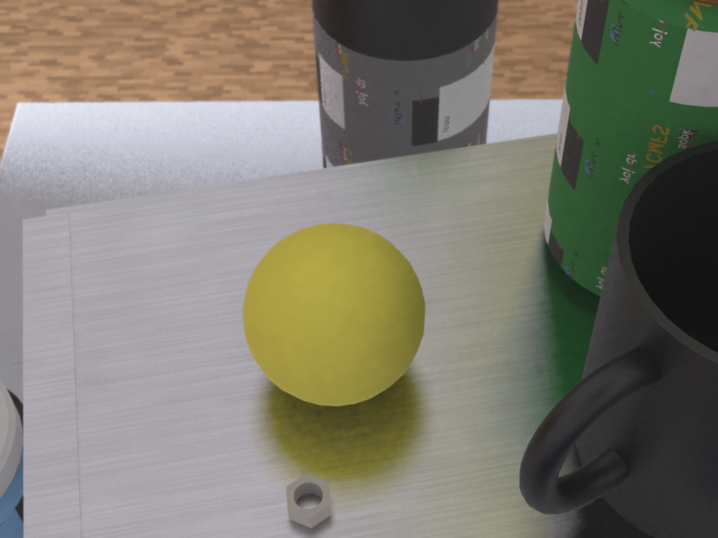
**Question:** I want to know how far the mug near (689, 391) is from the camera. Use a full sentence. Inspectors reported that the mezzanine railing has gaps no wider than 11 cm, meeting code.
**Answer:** The range from the camera to the mug near (689, 391) is 28 cm.

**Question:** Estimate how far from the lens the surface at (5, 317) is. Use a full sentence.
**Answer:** Seen from the camera, the surface at (5, 317) lies at a depth of 63 cm.

